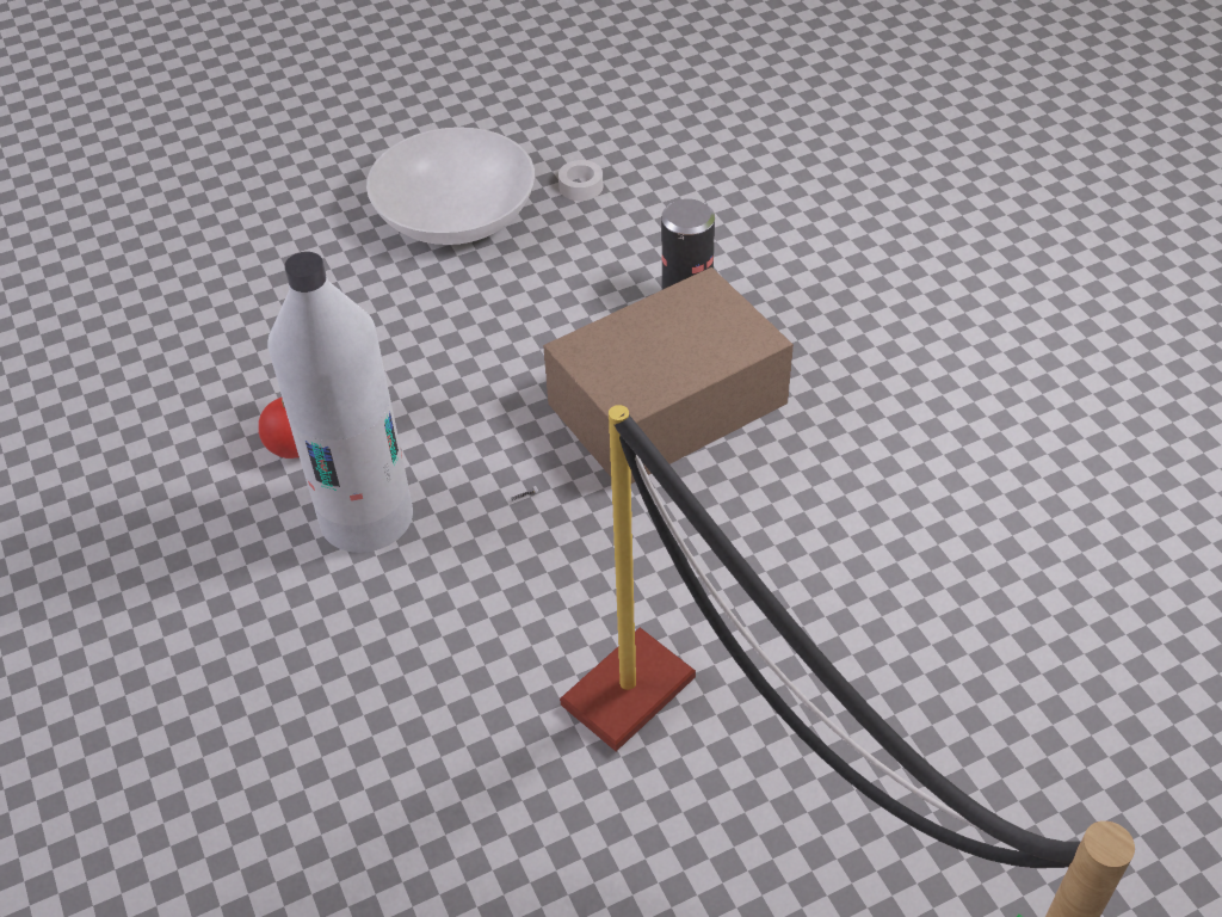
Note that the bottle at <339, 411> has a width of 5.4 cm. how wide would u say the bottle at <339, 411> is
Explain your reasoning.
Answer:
Real span = 5.4 cm (from the question)
There's nothing to calculate: the width is 5.4 cm.
